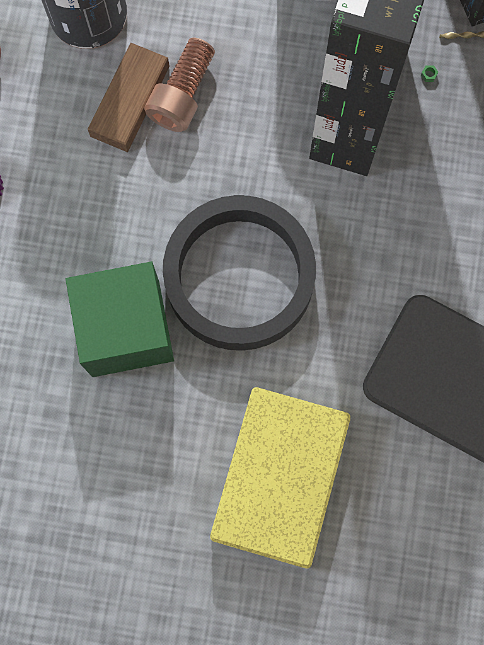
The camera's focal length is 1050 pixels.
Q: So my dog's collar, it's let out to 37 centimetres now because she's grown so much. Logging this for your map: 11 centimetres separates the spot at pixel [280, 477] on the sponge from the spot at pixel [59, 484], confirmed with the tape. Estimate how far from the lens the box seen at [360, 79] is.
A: 44.5 centimetres
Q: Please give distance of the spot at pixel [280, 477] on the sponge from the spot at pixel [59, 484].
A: 11 centimetres
